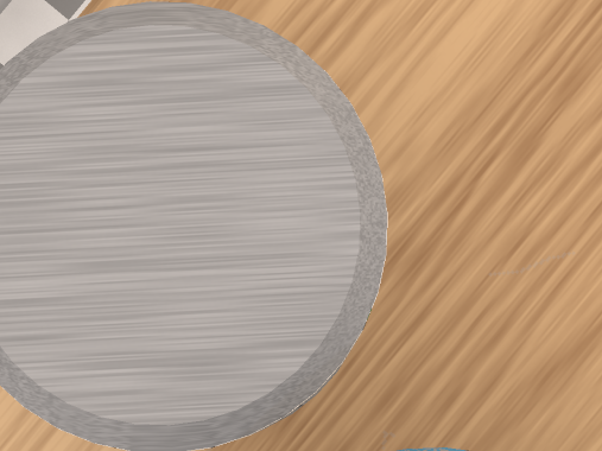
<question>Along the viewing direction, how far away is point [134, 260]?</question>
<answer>40.7 centimeters.</answer>
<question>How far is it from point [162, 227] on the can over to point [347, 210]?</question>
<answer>2.7 centimeters.</answer>
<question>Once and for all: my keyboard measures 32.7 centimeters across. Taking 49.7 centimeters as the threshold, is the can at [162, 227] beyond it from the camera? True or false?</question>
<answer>False.</answer>
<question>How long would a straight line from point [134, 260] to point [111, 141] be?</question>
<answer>1.8 centimeters.</answer>
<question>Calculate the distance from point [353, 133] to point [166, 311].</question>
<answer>3.7 centimeters.</answer>
